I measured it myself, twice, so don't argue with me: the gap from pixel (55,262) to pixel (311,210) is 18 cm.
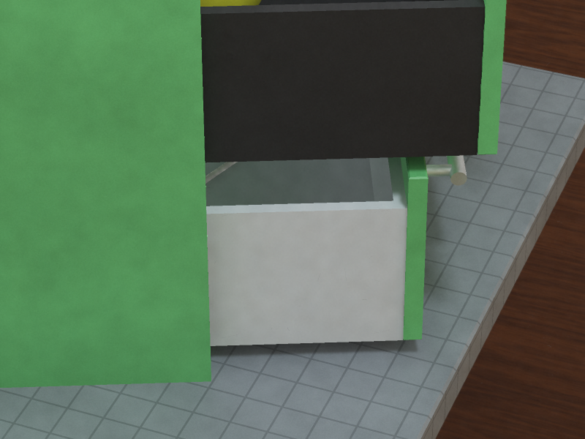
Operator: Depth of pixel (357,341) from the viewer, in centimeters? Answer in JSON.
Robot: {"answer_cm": 174}
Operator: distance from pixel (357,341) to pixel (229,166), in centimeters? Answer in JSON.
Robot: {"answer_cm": 23}
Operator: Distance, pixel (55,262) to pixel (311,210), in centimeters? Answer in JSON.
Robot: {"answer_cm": 18}
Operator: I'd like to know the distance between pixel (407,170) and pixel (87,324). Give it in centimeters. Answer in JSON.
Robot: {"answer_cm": 25}
